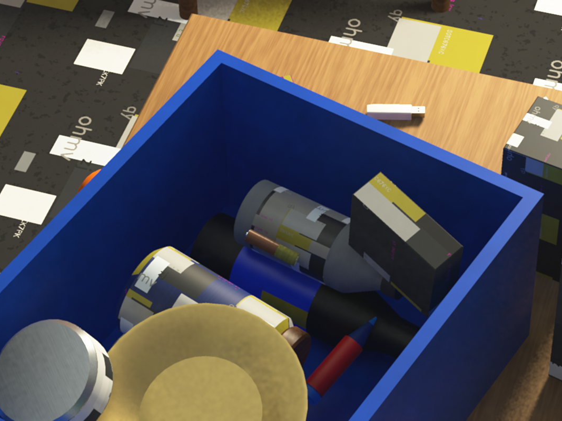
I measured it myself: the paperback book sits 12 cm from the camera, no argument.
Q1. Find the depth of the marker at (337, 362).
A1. 166 cm.

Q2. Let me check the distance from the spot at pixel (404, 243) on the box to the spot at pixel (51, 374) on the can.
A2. 27 cm.

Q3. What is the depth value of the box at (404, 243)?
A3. 156 cm.

